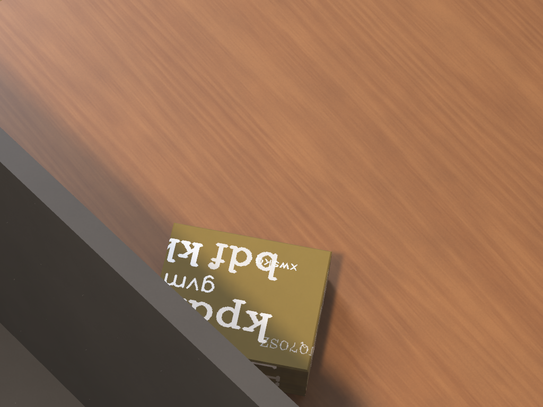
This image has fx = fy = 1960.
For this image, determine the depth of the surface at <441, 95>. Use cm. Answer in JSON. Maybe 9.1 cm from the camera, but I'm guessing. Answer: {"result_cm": 108.5}
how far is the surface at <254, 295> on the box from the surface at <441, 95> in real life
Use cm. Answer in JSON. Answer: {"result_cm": 18.2}
